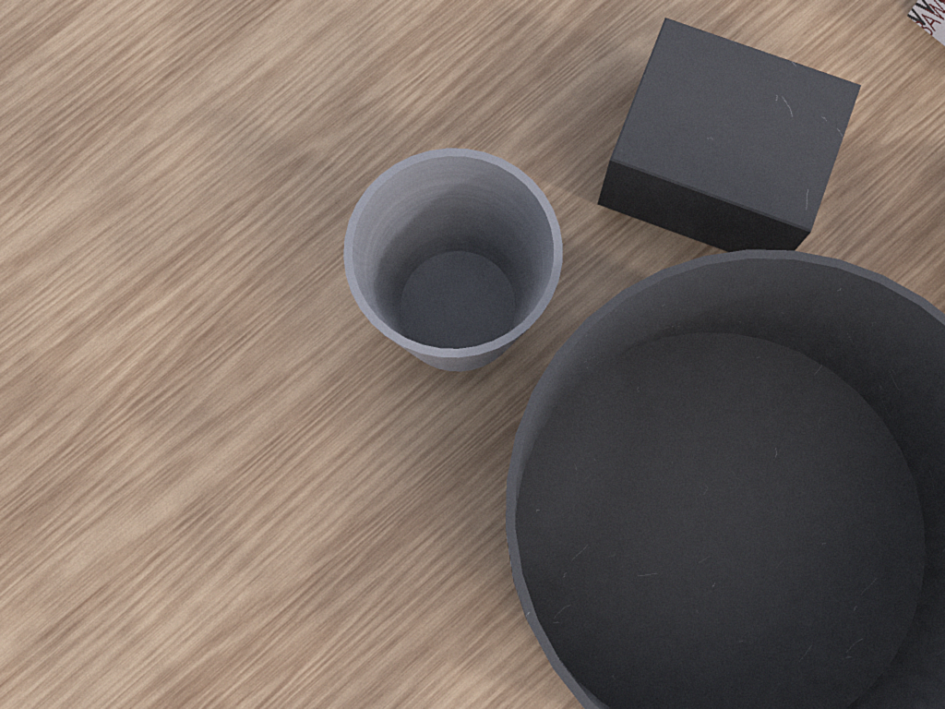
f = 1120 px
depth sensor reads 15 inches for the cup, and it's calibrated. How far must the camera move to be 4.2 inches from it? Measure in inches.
That comes to 10.8 inches.
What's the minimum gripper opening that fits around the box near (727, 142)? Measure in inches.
The width of the box near (727, 142) is 2.6 inches.
